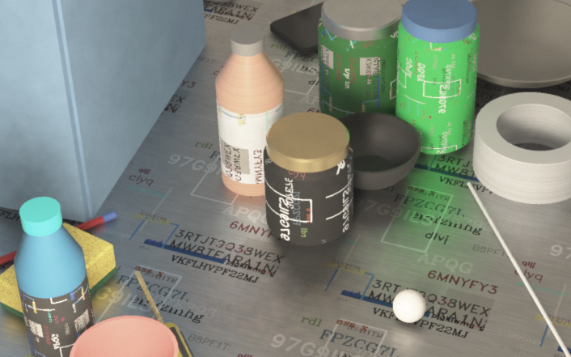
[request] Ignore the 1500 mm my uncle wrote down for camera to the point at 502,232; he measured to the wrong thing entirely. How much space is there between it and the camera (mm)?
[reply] 1208
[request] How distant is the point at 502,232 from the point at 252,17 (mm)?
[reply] 451
